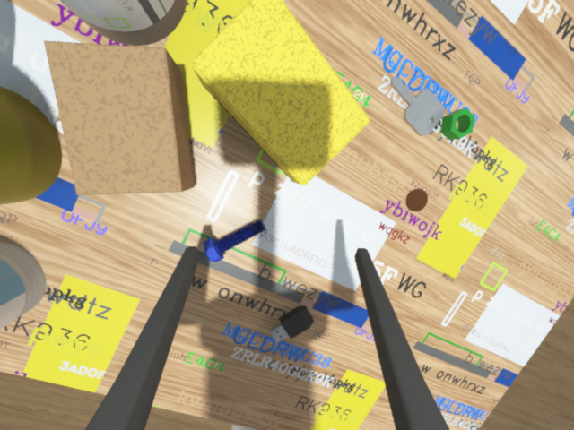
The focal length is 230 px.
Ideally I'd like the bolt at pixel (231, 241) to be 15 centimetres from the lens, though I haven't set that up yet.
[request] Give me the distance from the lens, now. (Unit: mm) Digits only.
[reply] 160
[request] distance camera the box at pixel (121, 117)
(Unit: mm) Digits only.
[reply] 117
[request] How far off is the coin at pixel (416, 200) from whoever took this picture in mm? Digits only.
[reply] 189
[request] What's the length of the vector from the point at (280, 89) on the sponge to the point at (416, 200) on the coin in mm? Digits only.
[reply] 141
